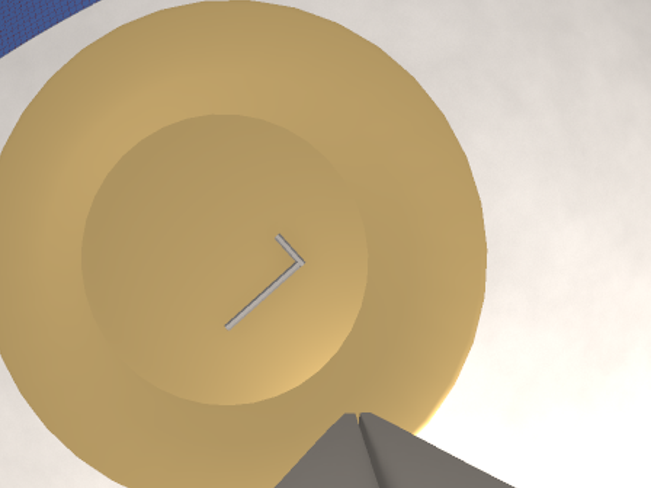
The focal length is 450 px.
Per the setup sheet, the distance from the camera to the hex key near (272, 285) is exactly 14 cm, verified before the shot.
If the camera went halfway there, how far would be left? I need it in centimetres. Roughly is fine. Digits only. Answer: 7
